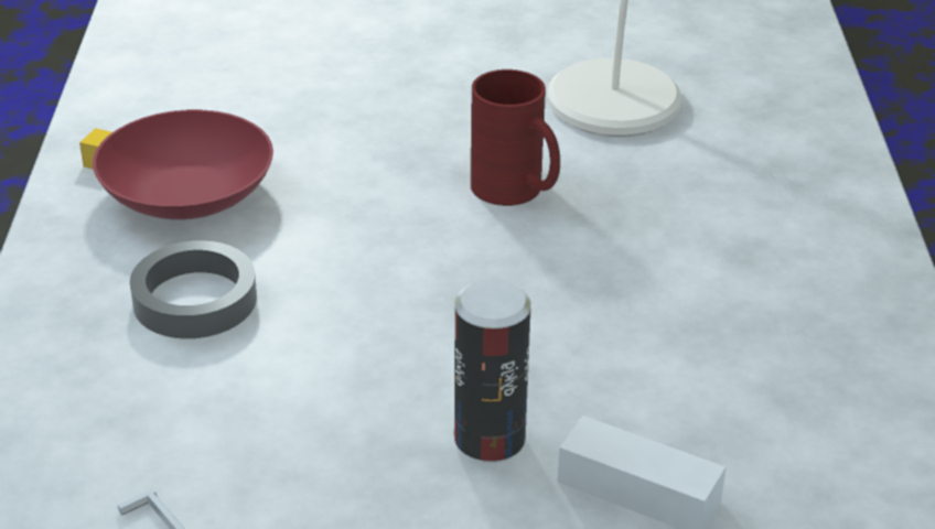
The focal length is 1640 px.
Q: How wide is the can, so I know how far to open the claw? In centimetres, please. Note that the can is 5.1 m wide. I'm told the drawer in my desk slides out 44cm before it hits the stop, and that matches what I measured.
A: Roughly 5.1cm. The 5.1 m figure must have the wrong number or unit.
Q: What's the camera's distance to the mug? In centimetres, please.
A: ~142.2cm.
